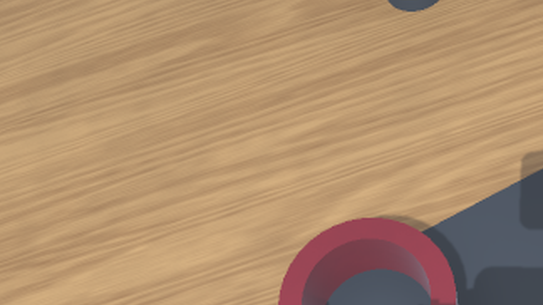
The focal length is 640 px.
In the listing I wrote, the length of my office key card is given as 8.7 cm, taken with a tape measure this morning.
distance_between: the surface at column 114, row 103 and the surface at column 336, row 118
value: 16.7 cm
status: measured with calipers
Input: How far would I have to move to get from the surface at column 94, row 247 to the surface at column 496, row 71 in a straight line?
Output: 27.9 cm.
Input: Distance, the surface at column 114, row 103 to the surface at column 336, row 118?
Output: 16.7 cm.
